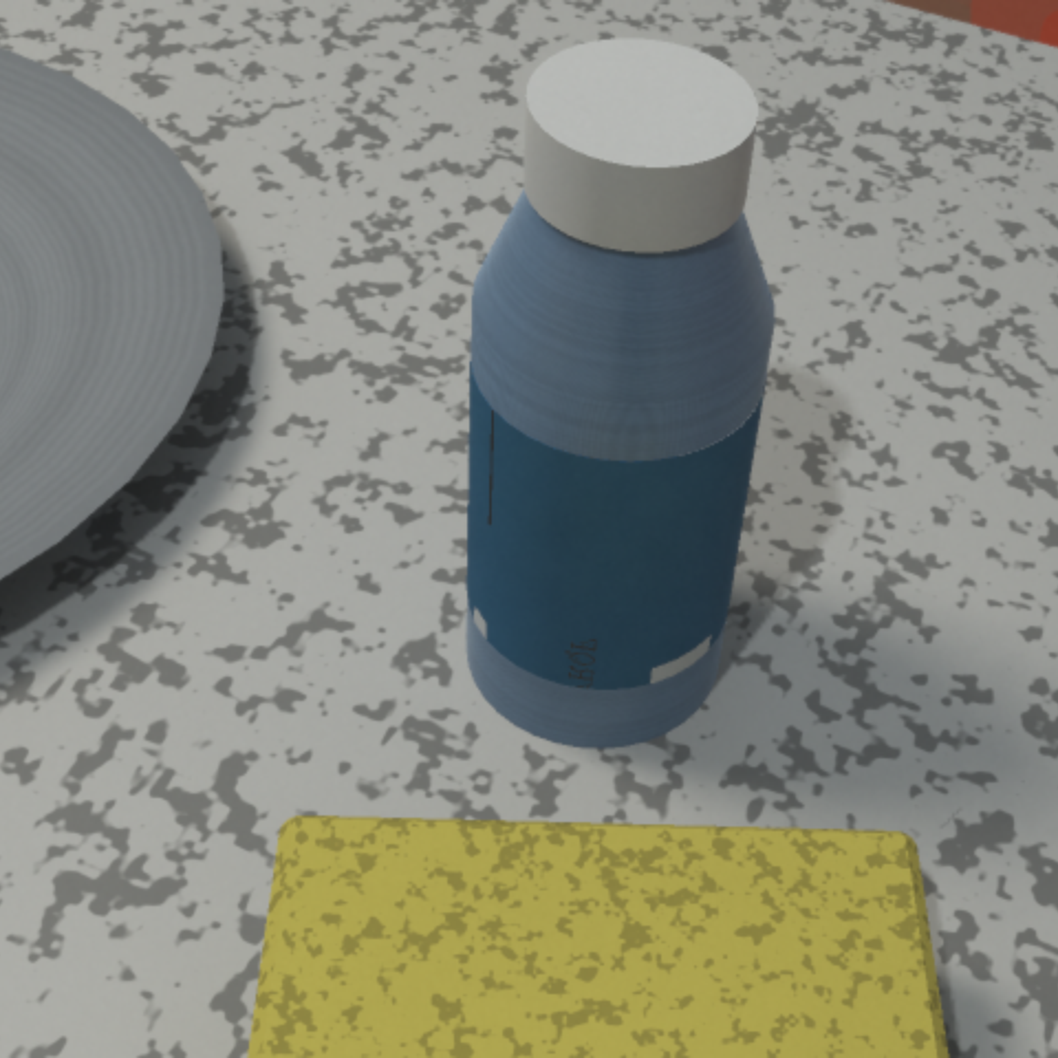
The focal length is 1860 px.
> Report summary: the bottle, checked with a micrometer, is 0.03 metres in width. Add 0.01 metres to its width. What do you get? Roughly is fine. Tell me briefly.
It works out to 0.04 metres.
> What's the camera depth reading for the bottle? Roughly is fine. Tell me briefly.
The depth is 0.18 metres.
